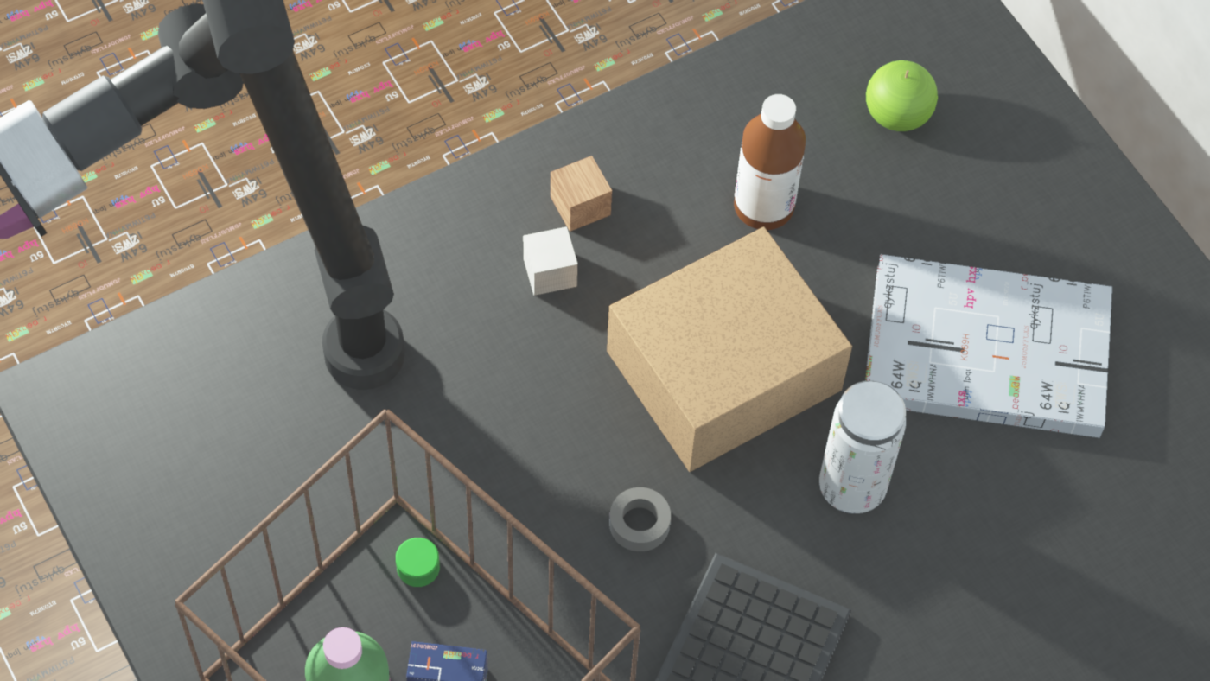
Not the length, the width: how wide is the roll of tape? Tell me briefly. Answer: Something like 0.05m.
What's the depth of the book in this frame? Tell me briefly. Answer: It's 2.26m away.
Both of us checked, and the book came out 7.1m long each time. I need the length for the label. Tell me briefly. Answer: That 7.1m doesn't fit this picture. I'd estimate 0.22m.
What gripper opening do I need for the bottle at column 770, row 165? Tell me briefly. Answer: About 0.06m across.
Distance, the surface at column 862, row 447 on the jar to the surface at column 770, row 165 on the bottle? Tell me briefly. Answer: 0.31m or so.
